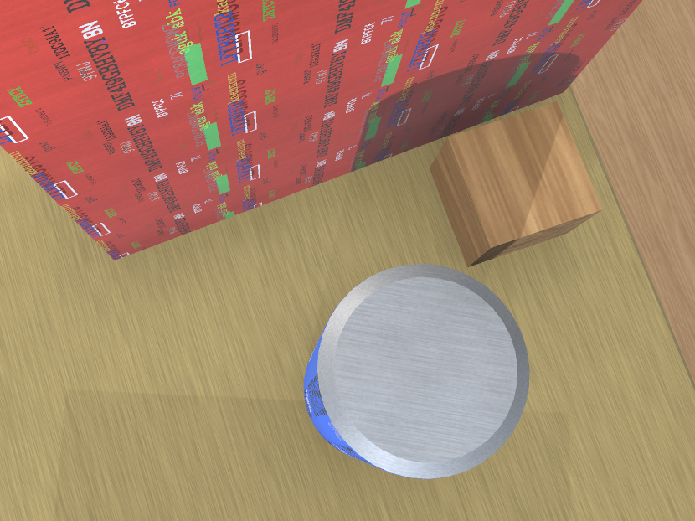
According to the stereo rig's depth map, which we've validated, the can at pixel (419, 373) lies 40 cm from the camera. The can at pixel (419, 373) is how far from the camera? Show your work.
Depth ≈ 40.0 cm (from the question)
So the depth is 40.0 cm.
